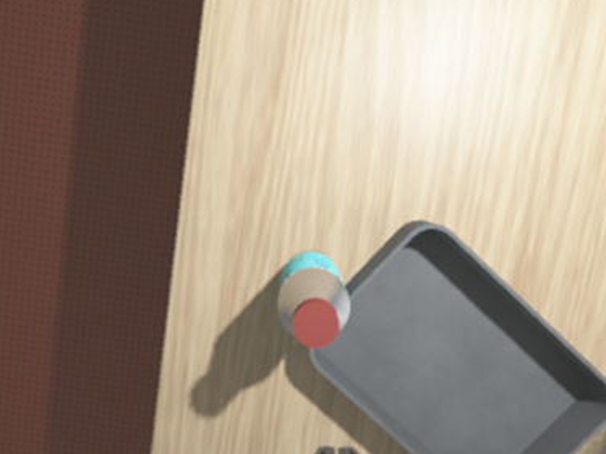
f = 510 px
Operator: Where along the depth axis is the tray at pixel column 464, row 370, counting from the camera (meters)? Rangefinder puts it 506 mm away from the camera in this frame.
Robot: 0.506
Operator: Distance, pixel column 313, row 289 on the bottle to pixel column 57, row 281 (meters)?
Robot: 1.221
